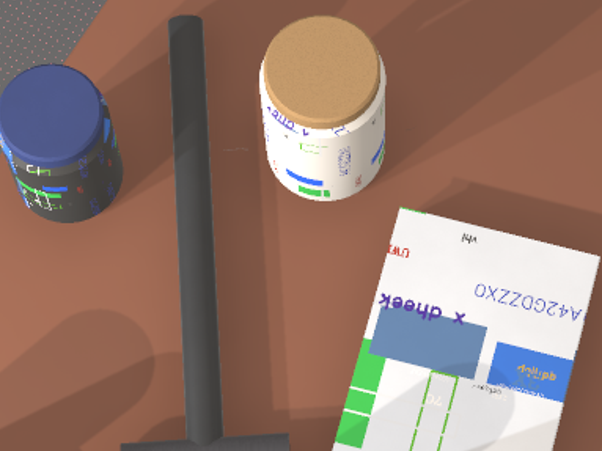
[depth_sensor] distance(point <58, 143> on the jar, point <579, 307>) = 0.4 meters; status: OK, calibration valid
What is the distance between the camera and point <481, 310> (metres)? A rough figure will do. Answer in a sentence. In camera coordinates, point <481, 310> has a depth of 1.8 meters.
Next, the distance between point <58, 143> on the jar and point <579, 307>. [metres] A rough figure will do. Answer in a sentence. The segment joining point <58, 143> on the jar and point <579, 307> has a length of 0.4 meters.
